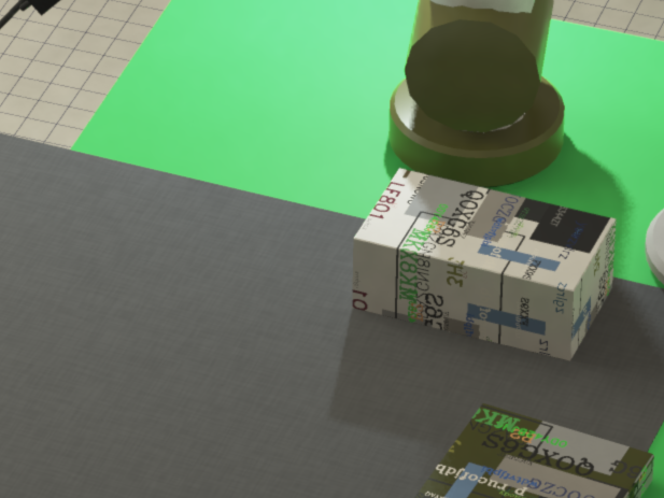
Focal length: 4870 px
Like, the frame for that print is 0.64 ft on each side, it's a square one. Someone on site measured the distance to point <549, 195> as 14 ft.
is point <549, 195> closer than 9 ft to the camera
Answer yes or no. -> No.
